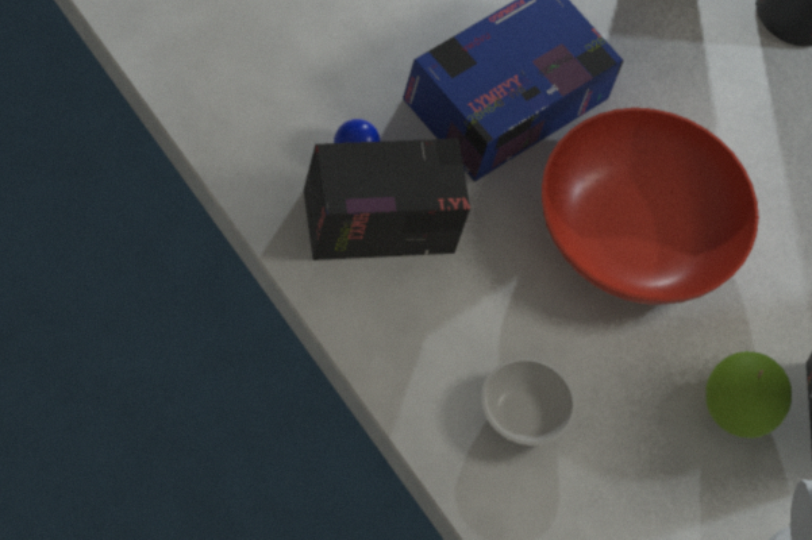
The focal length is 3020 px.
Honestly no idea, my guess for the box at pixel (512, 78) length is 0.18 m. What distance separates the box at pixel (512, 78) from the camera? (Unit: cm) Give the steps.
Physical span ≈ 16.8 cm
Edge pixels: (430, 129), (594, 27)
Span in pixels = √((594 - 430)² + (129 - 27)²) = 193 px
Distance = focal length · physical span / span in pixels = 3020 · 16.8 / 193 = 262.9 cm
